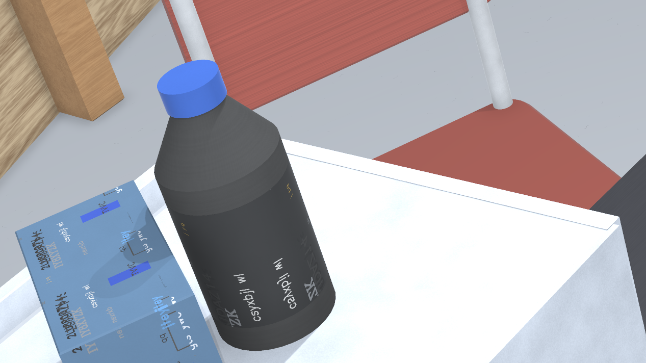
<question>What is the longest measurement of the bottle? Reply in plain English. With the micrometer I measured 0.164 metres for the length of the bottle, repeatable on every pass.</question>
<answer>The overall length of the bottle works out to 0.164 metres.</answer>
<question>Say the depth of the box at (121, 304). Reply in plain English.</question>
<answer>The distance from the camera to the box at (121, 304) is 0.785 metres.</answer>
